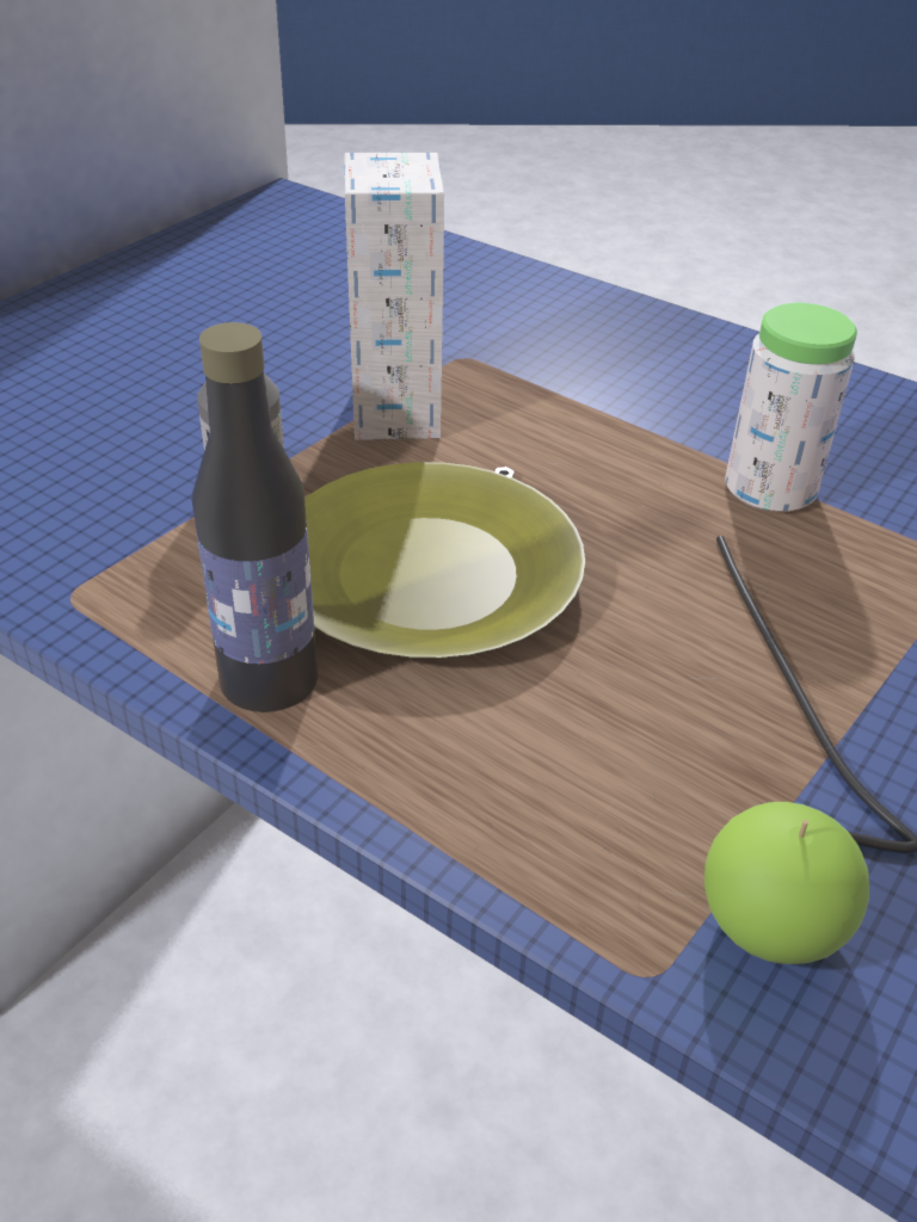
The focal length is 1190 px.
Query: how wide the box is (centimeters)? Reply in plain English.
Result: Around 6.7 cm, I'd say.
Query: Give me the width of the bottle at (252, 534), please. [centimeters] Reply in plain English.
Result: It measures about 5.8 cm.
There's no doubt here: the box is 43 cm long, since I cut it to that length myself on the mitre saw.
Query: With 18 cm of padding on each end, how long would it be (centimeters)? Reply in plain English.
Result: That comes to 79 cm.
